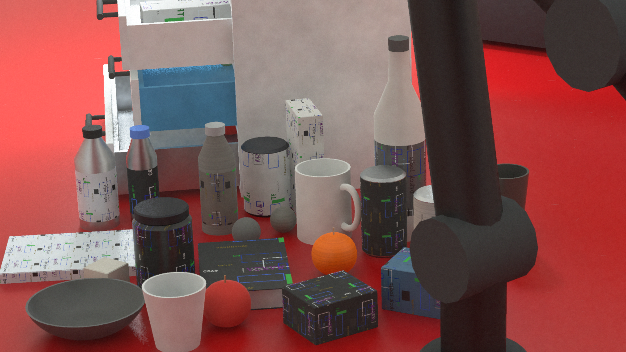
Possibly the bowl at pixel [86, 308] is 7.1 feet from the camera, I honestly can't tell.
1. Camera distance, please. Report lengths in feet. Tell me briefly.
Depth: 7.2 feet.
